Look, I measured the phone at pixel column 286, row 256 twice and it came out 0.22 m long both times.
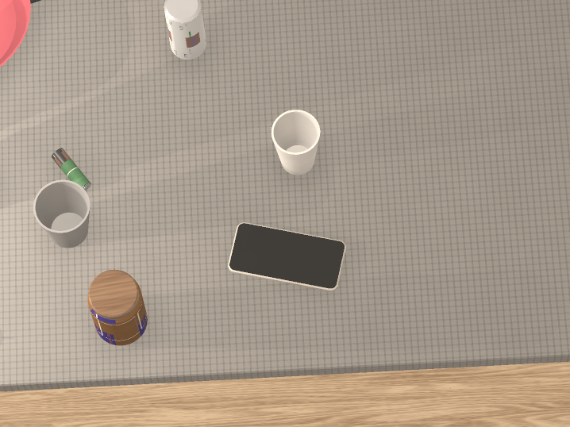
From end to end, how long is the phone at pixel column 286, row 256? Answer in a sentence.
The longest visible dimension of the phone at pixel column 286, row 256 is 0.22 m.
